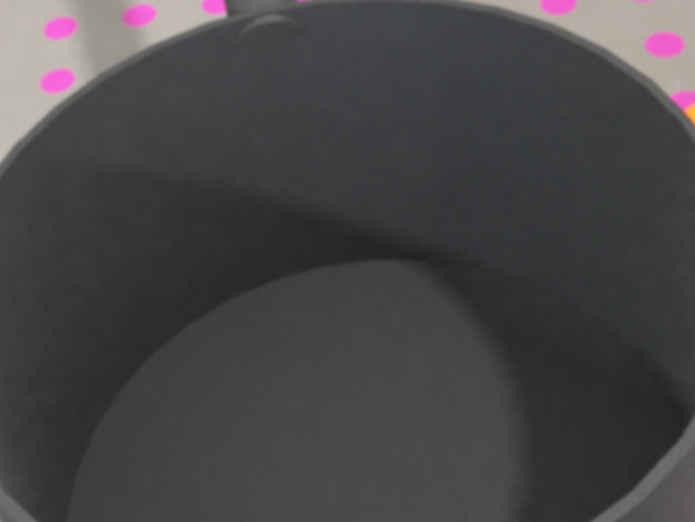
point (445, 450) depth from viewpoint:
472 mm
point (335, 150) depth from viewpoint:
488 mm
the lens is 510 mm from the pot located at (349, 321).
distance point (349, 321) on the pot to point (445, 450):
60 mm
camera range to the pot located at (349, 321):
510 mm
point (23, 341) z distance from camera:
438 mm
